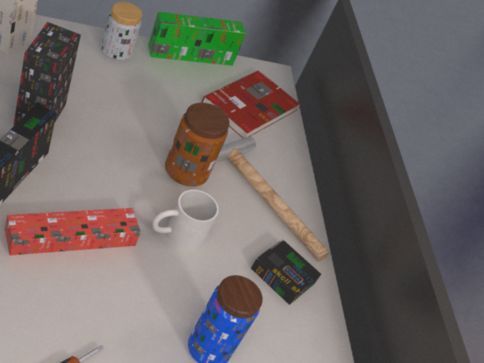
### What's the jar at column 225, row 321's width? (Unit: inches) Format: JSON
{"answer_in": 2.5}

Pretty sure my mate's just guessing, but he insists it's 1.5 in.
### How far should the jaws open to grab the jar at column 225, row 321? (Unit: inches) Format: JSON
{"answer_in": 2.5}

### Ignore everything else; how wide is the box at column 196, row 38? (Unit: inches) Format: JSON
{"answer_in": 3.6}

